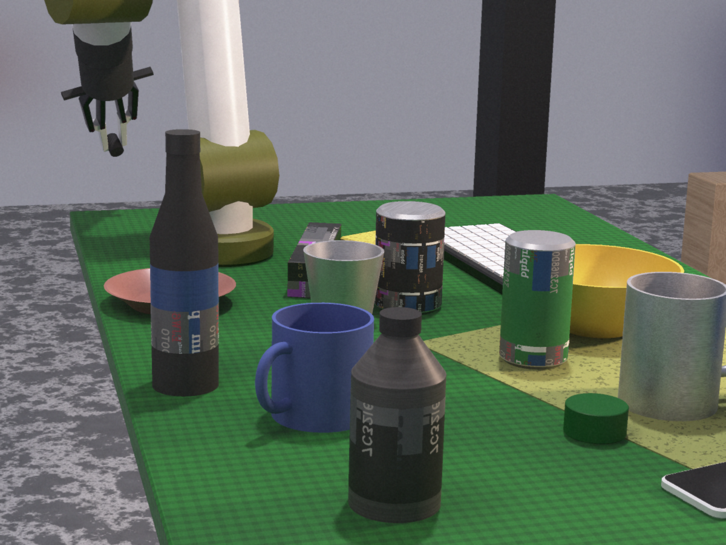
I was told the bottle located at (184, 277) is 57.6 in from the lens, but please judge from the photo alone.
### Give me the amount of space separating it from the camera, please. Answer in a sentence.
The distance between the lens and the bottle located at (184, 277) is 46.6 in.

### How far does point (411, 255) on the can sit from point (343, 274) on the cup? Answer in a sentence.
The direct distance between point (343, 274) on the cup and point (411, 255) on the can works out to 3.8 in.

